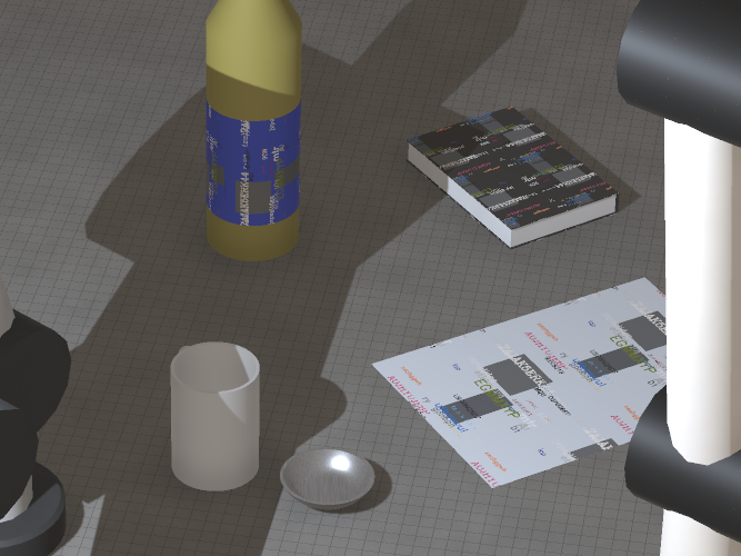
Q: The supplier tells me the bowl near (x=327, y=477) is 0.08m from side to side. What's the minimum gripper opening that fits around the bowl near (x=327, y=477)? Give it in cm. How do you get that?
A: Real span: about 8.0 cm (given)
So the width is 8.0 cm.
